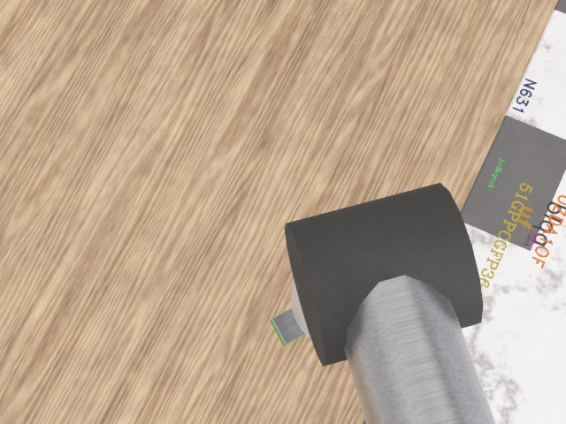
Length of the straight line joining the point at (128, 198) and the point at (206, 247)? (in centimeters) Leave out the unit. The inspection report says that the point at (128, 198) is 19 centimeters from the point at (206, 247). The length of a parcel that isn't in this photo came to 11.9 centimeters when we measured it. 19
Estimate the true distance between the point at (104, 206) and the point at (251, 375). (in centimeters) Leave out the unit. 45.7
